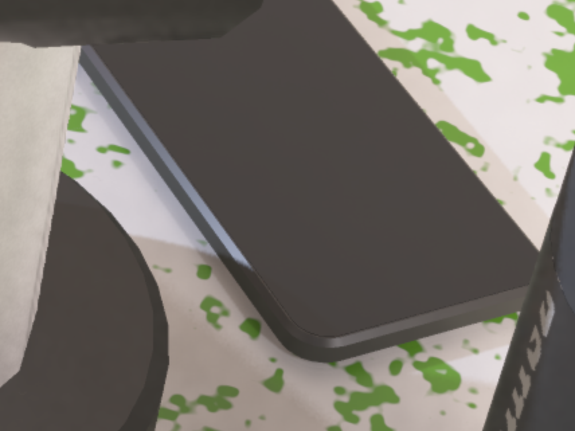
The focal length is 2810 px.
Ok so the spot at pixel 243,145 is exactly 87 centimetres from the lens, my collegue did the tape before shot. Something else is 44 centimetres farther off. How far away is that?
131 centimetres.
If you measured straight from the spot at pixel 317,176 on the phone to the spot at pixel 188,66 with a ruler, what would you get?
~6.1 centimetres.
